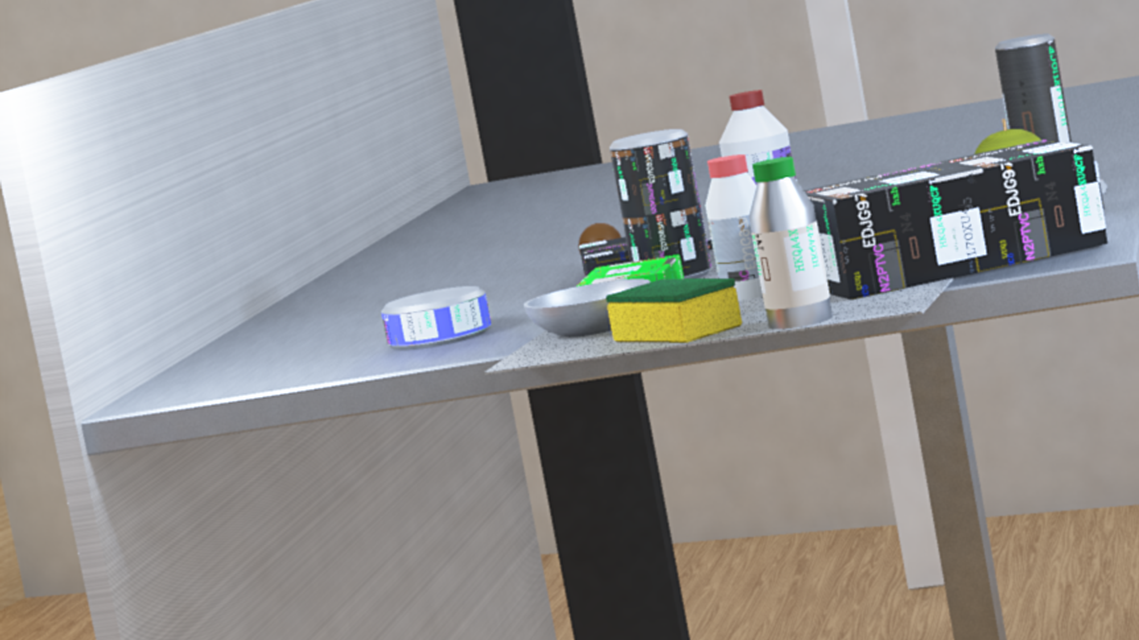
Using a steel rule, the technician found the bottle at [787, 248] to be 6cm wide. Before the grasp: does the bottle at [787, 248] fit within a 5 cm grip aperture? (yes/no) No
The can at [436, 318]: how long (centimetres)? 11
